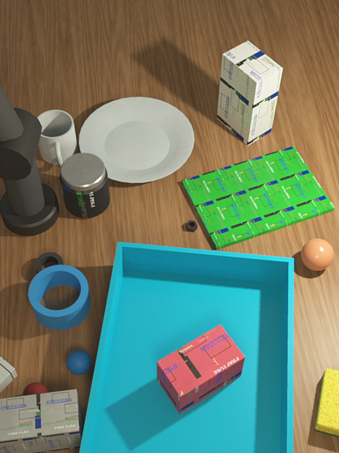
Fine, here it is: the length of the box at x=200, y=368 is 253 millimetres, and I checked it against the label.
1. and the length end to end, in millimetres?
253 millimetres
